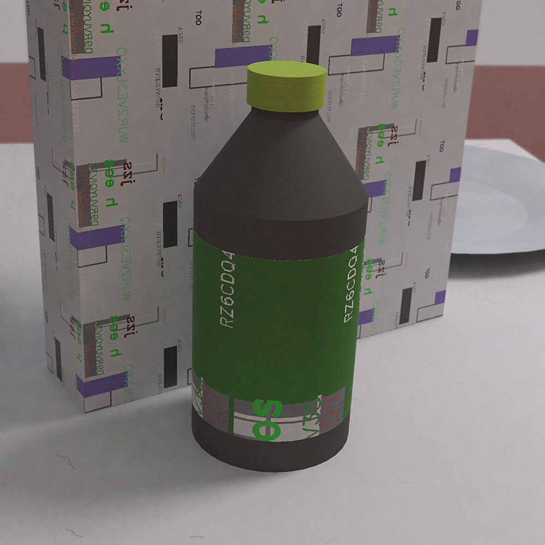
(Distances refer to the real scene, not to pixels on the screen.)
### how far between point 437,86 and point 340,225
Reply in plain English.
My estimate is 14 cm.

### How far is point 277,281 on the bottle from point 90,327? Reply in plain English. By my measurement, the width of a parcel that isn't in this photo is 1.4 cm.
Estimated: 10 cm.

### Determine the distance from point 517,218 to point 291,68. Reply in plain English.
It comes to 36 cm.

